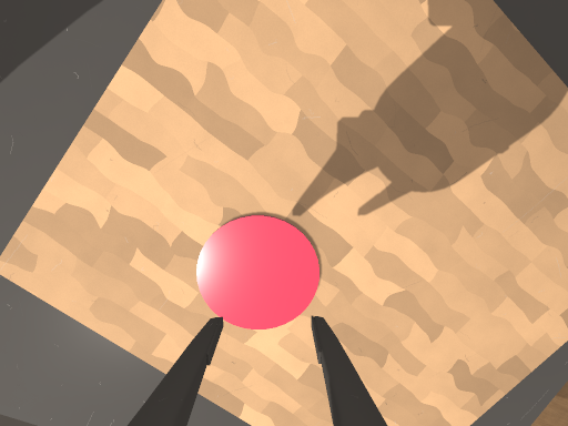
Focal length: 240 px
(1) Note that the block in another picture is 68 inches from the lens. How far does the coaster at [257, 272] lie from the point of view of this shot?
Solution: ~6.9 inches
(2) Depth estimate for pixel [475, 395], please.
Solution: ~8.3 inches
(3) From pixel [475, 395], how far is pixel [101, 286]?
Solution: ~12.8 inches
